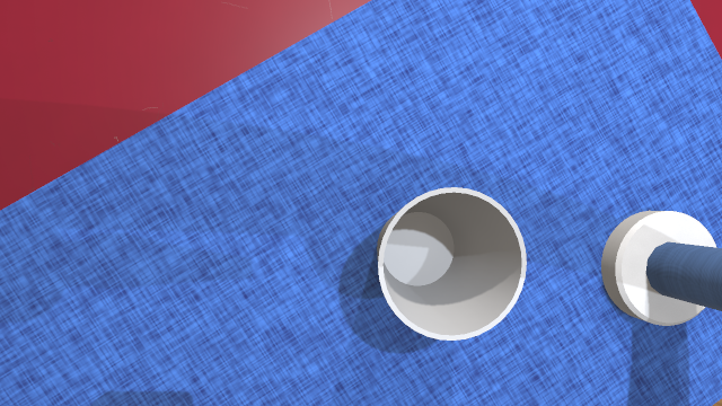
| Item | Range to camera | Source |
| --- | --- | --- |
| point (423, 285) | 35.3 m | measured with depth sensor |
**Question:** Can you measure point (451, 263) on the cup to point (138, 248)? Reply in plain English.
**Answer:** approx 23 centimetres

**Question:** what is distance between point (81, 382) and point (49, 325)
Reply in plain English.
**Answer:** Around 4.6 centimetres, point to point.

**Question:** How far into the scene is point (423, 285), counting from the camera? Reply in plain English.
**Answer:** That 35.3 m doesn't fit this picture. I'd estimate 35.3 centimetres.

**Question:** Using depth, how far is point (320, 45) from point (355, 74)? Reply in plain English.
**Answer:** Looks like 3.4 centimetres.

